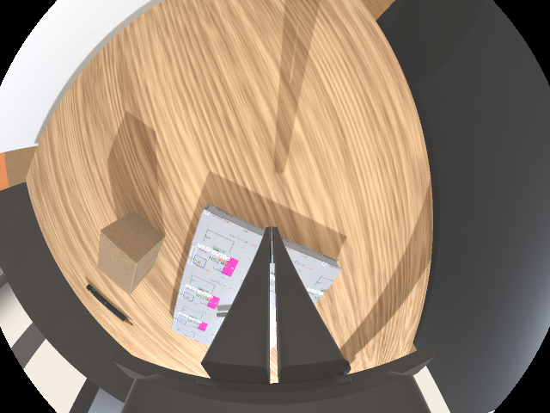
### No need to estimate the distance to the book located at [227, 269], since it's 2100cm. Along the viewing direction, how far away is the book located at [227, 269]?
2100cm can't be right. It looks like about 18cm.

